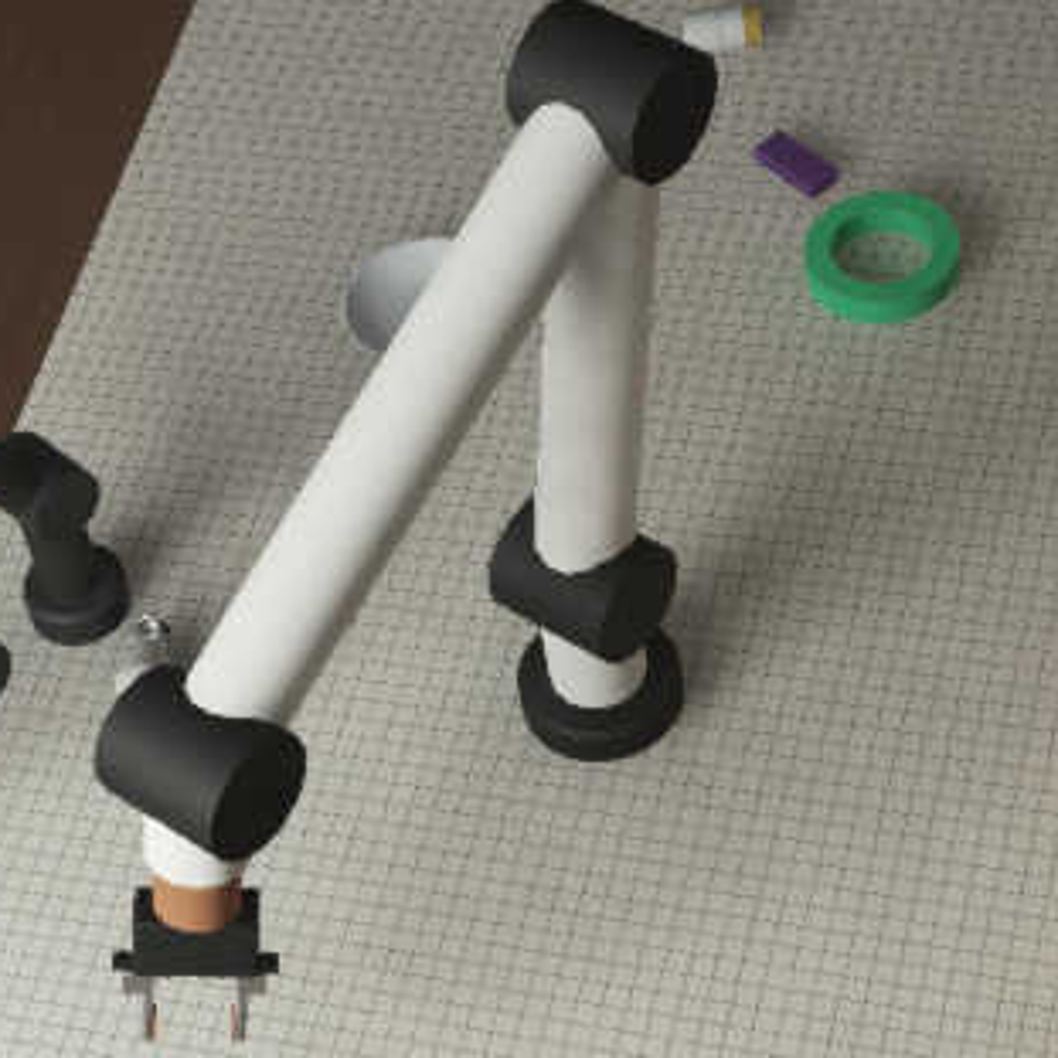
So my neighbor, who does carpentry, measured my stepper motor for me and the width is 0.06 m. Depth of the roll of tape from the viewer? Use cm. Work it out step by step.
Physical size ≈ 11.1 cm
Edge pixels: (804, 256), (957, 256)
Apparent size = 957 − 804 = 153 px
Focal length ≈ 3600 px
Distance from the camera = focal length × physical size ÷ apparent size = 3600 × 11.1 ÷ 153 = 261.2 cm
